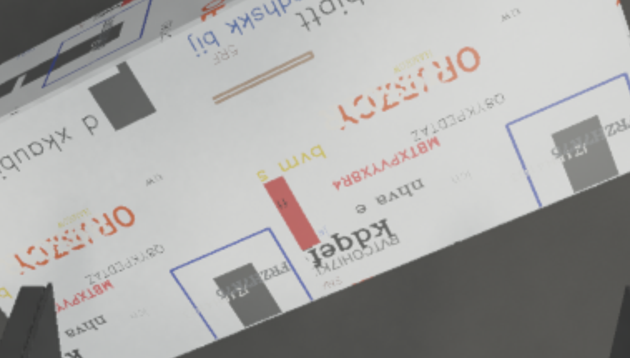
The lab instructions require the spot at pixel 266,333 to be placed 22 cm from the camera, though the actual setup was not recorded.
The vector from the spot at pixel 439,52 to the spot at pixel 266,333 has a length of 11 cm.
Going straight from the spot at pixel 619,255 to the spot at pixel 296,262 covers 10 cm.
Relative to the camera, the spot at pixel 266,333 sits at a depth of 27 cm.
